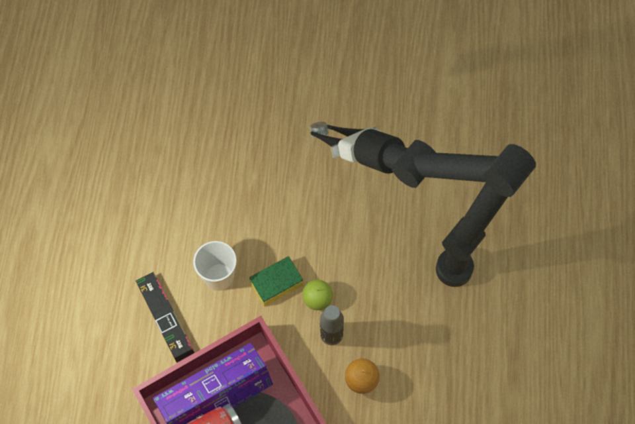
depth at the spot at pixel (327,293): 2.28 metres
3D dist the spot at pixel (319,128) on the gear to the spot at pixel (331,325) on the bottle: 0.41 metres
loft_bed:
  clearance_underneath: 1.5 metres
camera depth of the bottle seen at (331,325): 2.19 metres
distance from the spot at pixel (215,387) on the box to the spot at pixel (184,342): 0.15 metres
